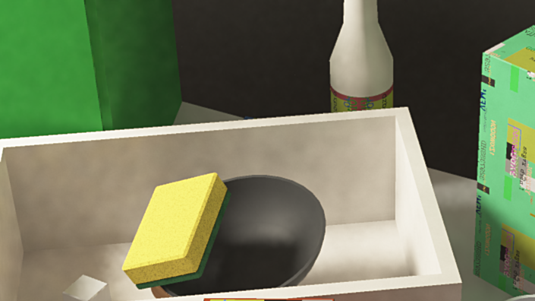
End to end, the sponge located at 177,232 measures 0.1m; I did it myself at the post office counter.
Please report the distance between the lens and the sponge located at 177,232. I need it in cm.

102.3 cm

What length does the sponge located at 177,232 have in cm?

10 cm

